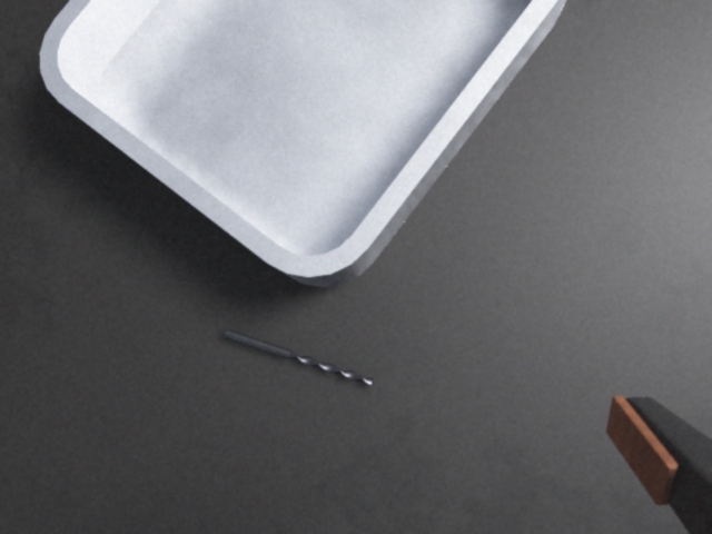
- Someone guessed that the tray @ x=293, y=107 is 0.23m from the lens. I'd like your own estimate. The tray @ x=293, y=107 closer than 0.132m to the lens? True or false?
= false
